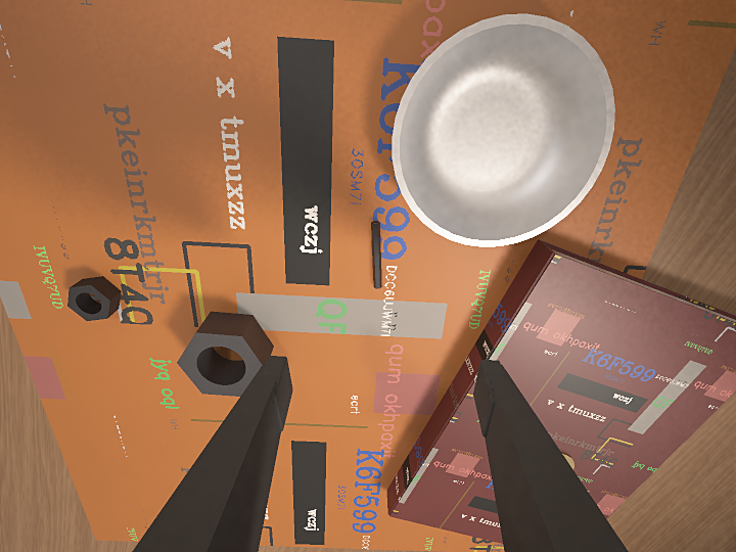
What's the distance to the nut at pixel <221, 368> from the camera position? 21.3cm
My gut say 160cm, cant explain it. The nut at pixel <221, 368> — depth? 21.3cm
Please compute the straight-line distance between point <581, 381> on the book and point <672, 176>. 10.8cm
